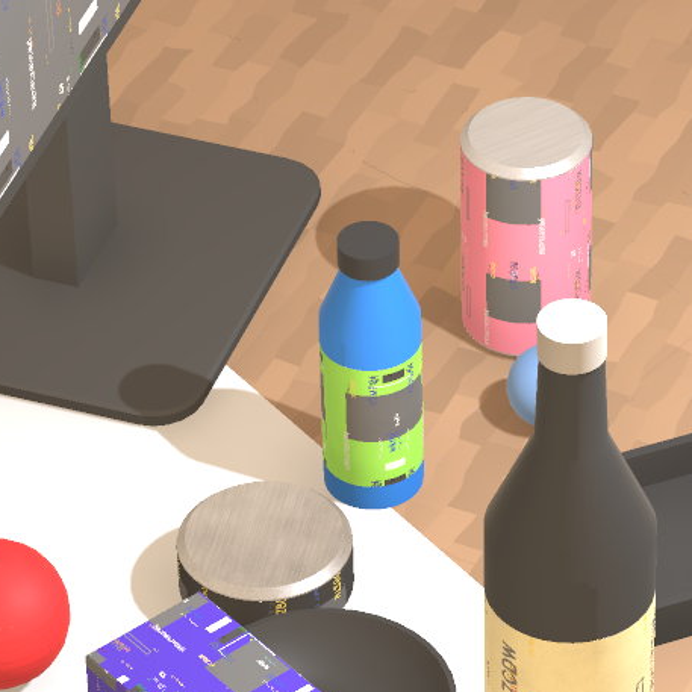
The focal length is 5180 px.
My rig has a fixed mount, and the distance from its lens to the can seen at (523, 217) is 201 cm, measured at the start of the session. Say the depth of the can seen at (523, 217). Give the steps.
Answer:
Distance ≈ 201.0 cm (from the question)
There's nothing to calculate: the depth is 201.0 cm.
